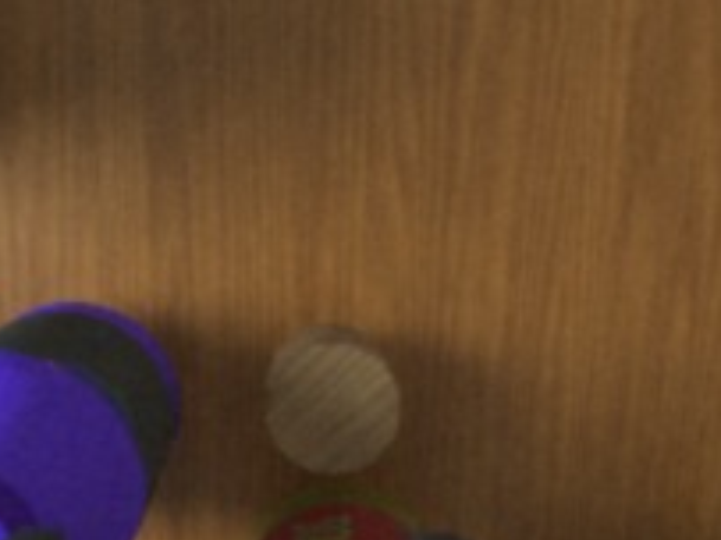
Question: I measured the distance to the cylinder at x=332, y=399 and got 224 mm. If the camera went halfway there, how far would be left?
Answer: 112 mm

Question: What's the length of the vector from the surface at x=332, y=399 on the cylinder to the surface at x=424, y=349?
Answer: 36 mm

